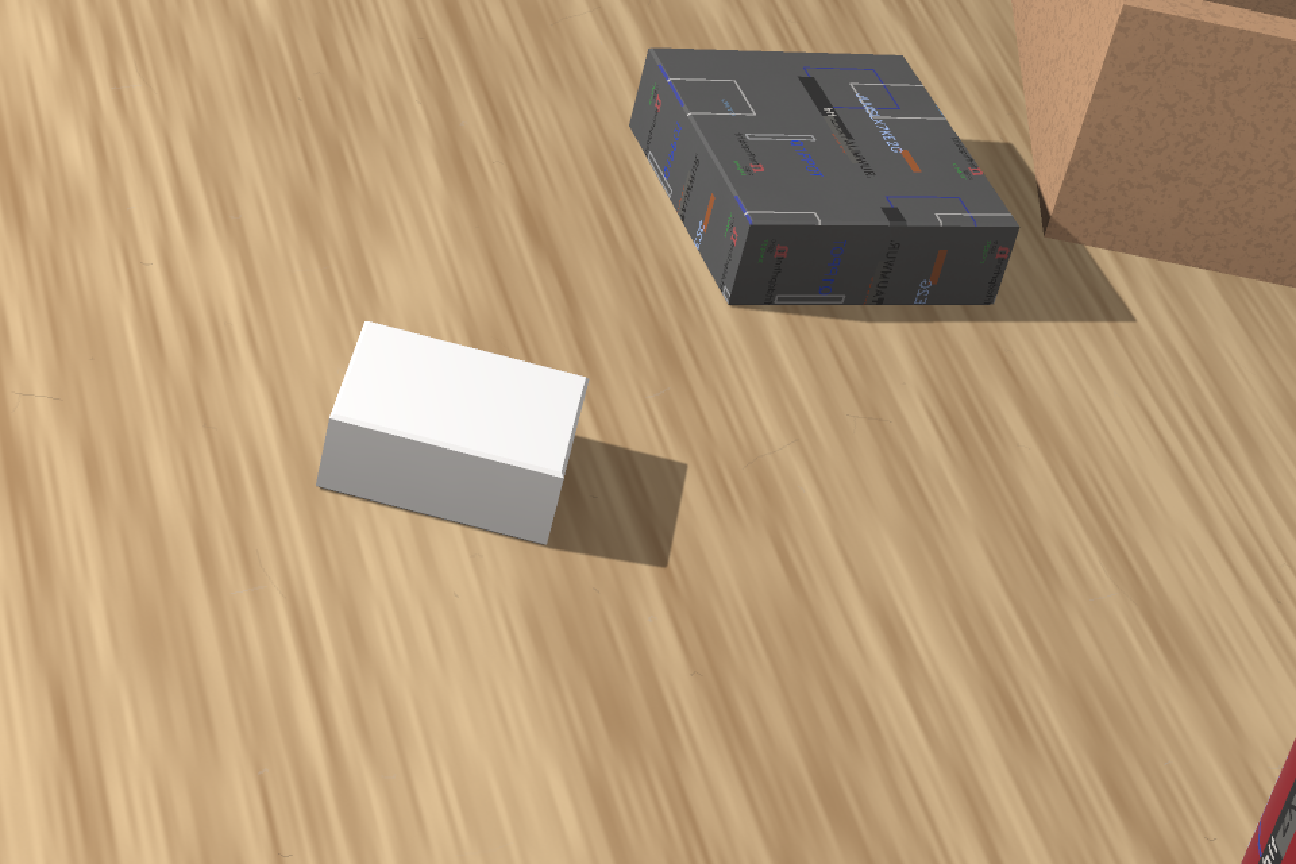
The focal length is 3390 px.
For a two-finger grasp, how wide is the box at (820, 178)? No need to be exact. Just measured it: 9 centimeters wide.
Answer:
9 centimeters
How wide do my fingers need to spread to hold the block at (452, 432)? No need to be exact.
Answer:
5 centimeters
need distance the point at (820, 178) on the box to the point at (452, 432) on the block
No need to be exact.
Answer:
16 centimeters
